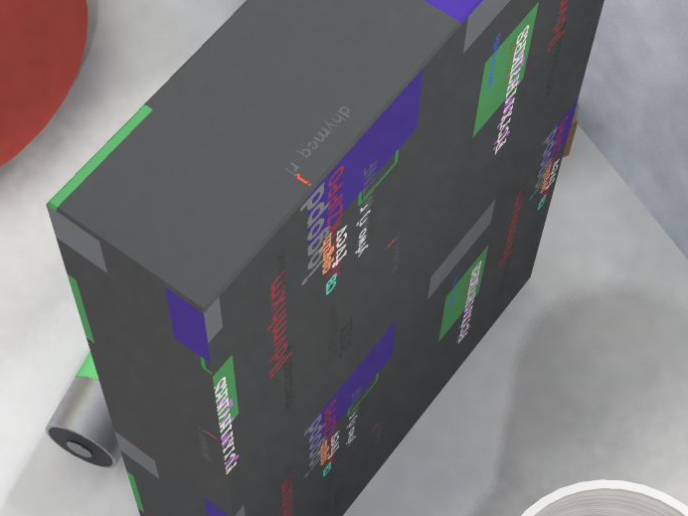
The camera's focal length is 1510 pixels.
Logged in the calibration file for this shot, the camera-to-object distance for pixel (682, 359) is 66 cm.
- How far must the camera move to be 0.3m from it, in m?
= 0.36
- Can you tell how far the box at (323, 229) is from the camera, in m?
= 0.391
